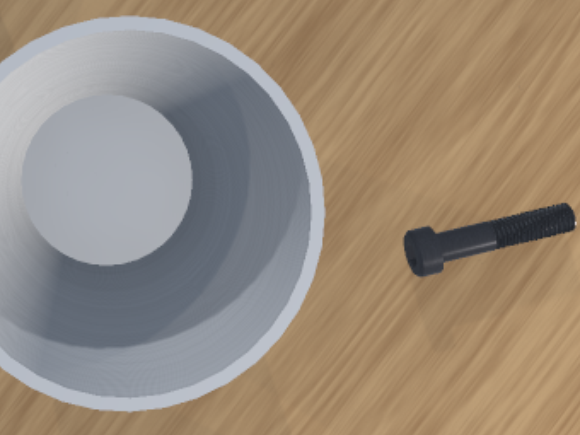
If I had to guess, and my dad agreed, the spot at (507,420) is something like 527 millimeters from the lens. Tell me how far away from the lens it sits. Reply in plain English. Looks like 377 millimeters.
